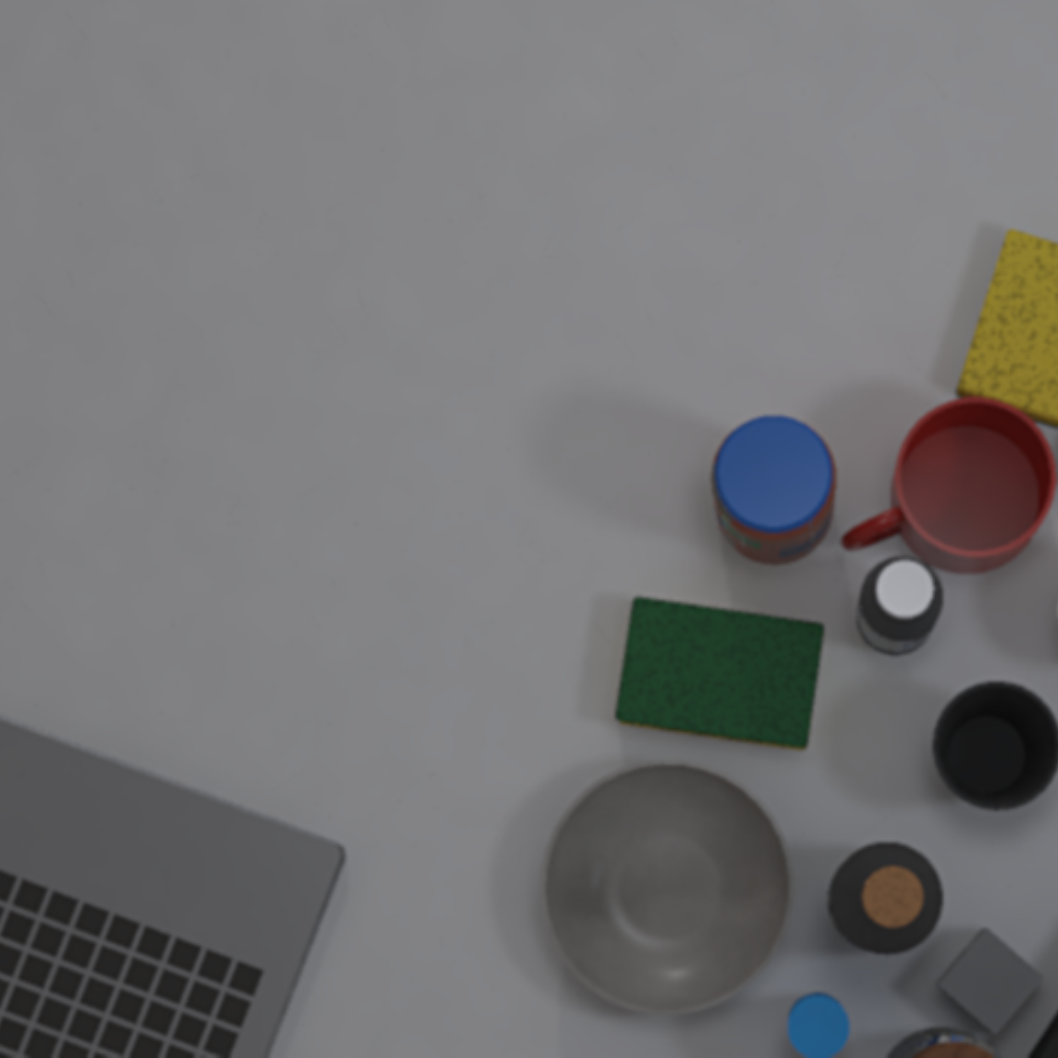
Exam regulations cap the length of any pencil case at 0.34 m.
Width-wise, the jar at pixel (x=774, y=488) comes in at 0.07 m.
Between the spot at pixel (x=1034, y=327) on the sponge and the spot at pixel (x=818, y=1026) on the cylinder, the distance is 0.42 m.
